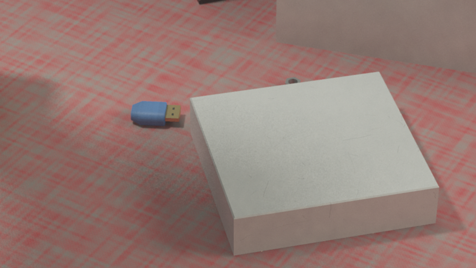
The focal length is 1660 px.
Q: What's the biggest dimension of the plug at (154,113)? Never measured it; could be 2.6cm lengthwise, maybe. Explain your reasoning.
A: Depth ≈ 106.4 cm
Endpoints: (131, 112), (180, 114)
Size in pixels = sqrt((180 - 131)^2 + (114 - 112)^2) = 49 px
Real size = depth * size in pixels / focal length = 106.4 * 49 / 1660 = 3.1 cm
